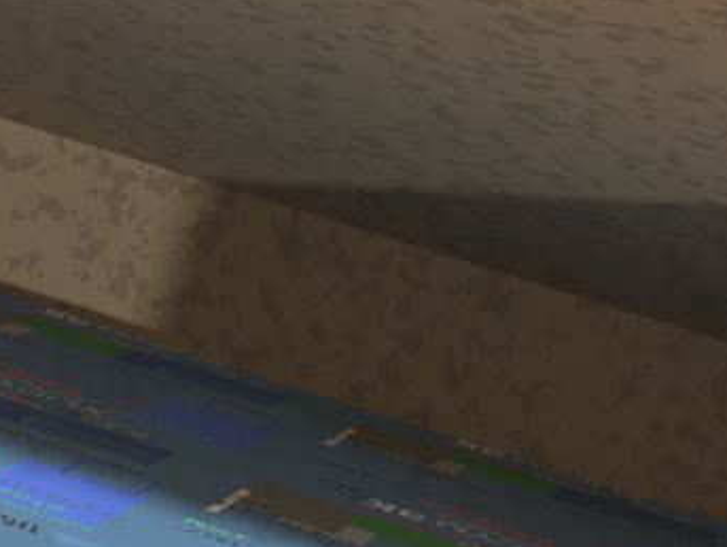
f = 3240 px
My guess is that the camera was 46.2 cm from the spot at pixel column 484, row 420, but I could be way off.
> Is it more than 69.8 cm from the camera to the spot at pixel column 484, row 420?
No
